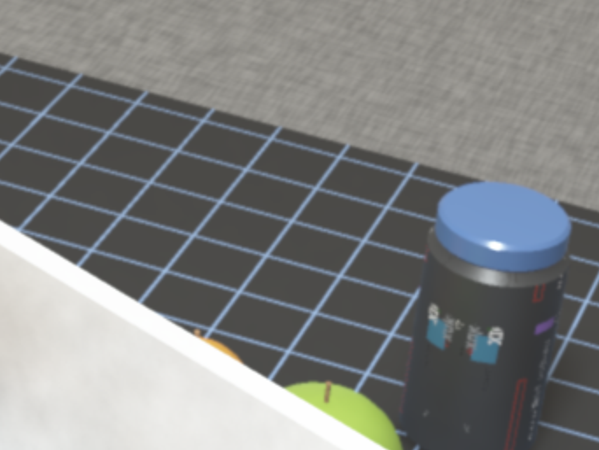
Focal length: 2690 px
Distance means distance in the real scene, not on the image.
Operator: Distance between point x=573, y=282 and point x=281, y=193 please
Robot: 0.18 m
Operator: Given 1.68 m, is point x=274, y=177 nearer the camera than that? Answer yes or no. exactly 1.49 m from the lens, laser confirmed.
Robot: yes
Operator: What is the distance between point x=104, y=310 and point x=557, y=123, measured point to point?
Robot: 1.83 m
